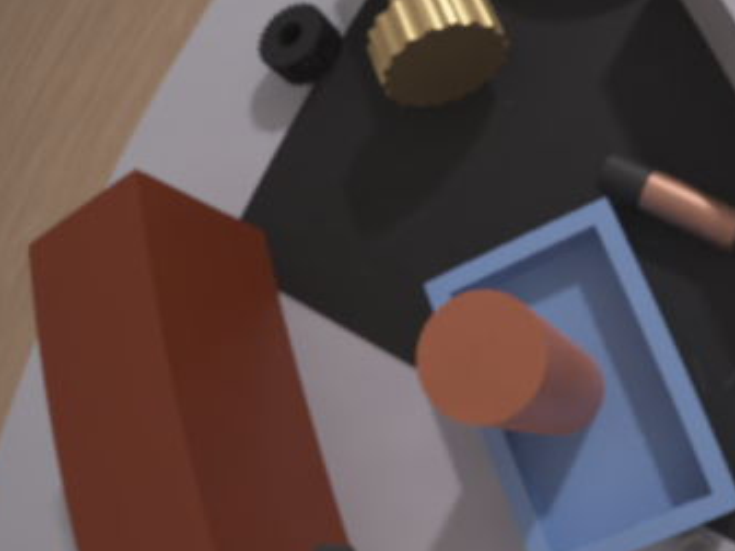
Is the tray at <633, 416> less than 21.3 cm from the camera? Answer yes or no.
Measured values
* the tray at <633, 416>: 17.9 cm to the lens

yes

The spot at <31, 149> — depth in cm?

135.5

